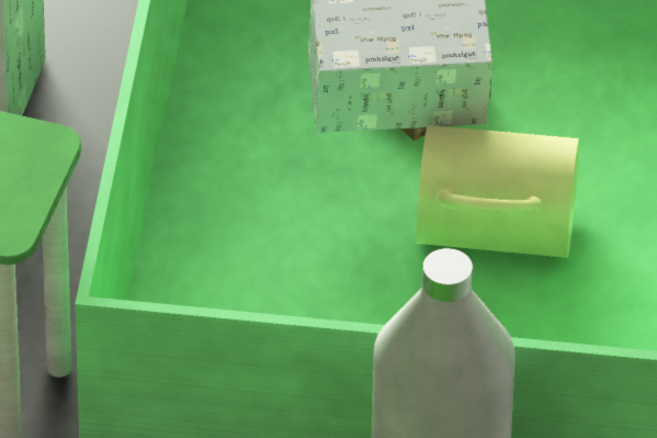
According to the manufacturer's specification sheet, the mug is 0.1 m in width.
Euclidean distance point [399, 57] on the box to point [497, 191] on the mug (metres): 0.1
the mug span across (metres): 0.1
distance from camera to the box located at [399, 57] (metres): 3.6
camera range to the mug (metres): 3.6
